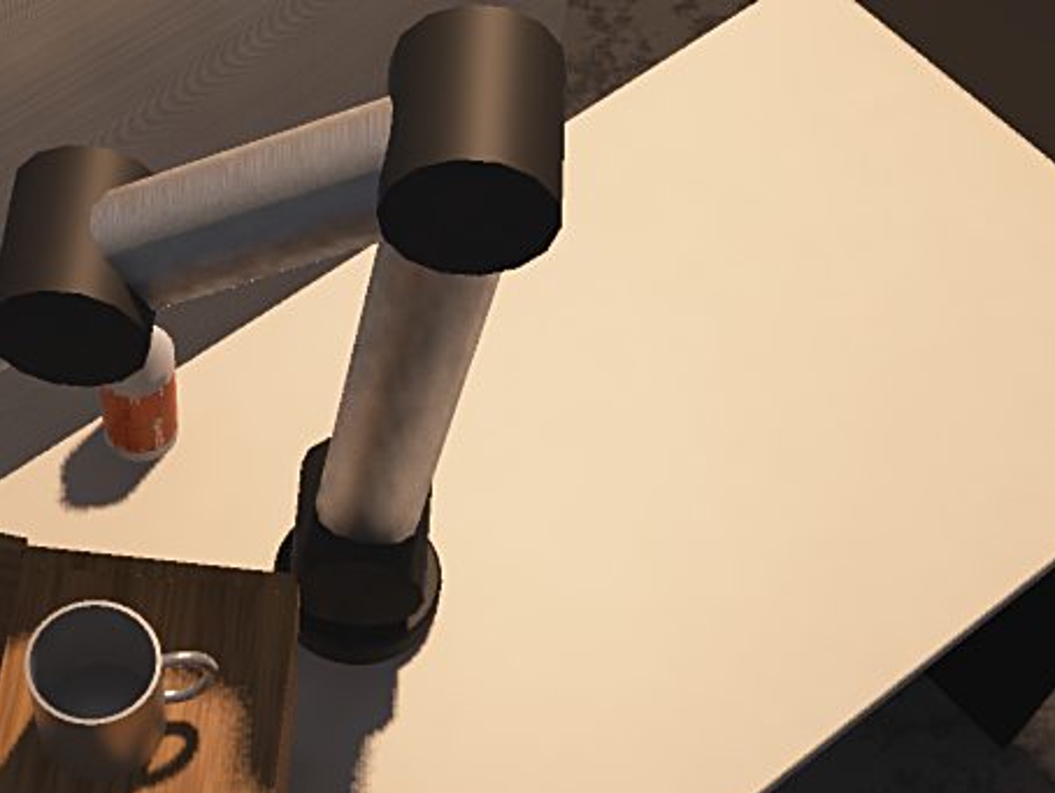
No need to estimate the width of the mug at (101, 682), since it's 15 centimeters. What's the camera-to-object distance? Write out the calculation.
Real size ≈ 15.0 cm (from the question)
Edges: (38, 630), (164, 737)
Size in the image = √((164 − 38)² + (737 − 630)²) = 165 px
Focal length ≈ 2020 px
Depth = focal length × real size / size in the image = 2020 × 15.0 / 165 = 183.6 cm
